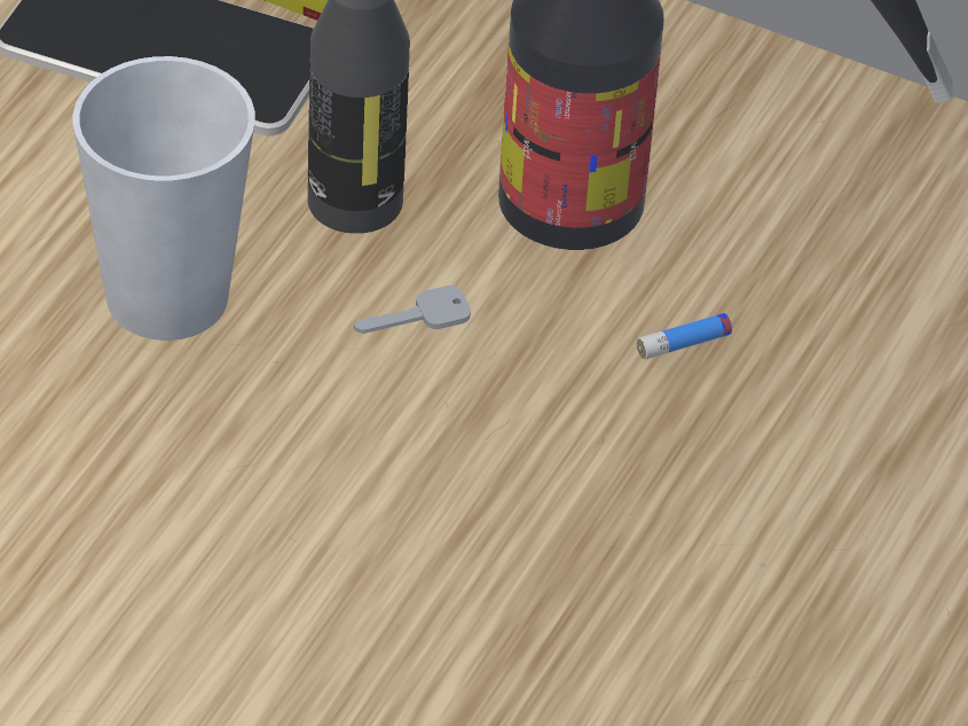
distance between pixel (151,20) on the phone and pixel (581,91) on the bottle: 0.9 feet
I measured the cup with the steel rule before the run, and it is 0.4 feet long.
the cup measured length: 0.4 feet
